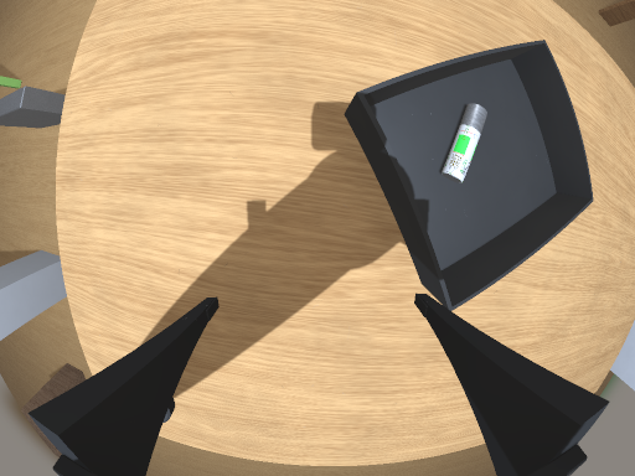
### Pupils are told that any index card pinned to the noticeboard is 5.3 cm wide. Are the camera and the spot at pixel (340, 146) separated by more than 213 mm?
Nope.

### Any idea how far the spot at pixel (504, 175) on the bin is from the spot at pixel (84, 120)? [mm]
They're about 400 mm apart.

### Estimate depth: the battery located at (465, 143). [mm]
164 mm from the camera.

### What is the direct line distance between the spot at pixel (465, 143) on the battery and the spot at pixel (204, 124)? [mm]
Estimated: 199 mm.

